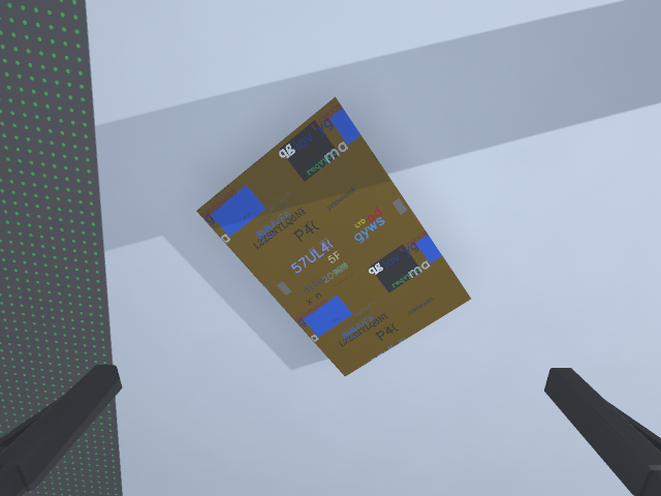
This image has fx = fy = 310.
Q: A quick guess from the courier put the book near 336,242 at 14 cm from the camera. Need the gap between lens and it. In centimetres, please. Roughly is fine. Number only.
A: 22
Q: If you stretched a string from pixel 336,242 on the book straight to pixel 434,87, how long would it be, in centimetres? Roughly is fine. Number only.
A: 13
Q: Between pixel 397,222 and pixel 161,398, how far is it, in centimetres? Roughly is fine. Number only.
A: 28
